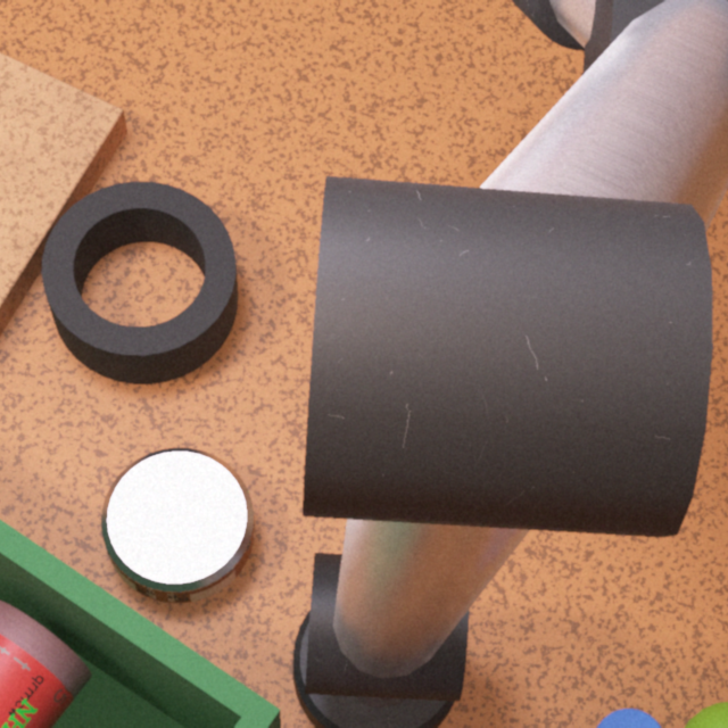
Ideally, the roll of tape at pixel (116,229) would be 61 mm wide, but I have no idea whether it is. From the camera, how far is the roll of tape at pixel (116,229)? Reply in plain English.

Depth: 1100 mm.

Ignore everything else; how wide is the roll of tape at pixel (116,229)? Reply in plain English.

About 110 mm.

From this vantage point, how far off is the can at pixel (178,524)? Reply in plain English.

I'd say 1030 mm.

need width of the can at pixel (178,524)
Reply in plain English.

84 mm or so.

